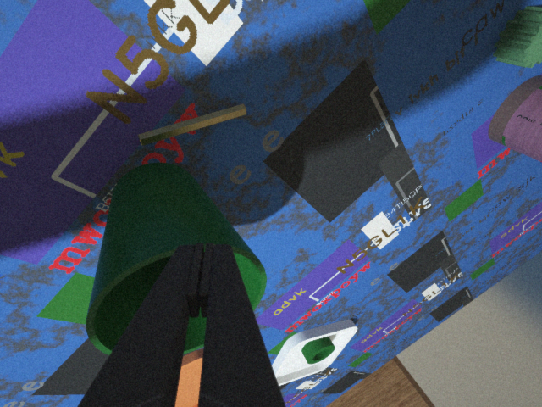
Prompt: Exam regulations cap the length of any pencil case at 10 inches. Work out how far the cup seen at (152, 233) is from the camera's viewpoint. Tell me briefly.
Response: About 4.7 inches.

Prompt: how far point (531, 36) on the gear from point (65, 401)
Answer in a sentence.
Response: My estimate is 21.4 inches.

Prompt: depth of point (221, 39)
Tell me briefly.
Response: About 6.3 inches.

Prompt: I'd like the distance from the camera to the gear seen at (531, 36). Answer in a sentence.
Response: I'd say 9.3 inches.

